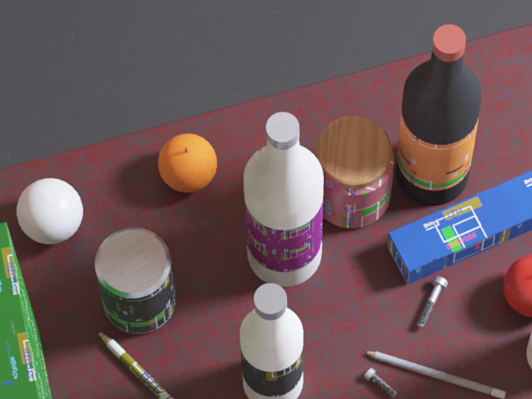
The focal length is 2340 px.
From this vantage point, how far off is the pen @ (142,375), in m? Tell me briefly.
About 2.34 m from the camera.

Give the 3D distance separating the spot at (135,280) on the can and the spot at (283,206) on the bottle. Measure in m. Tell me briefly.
Estimated: 0.17 m.

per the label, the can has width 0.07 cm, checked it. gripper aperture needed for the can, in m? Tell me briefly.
About 0.07 m, going by the photo. Is 0.07 cm a typo?

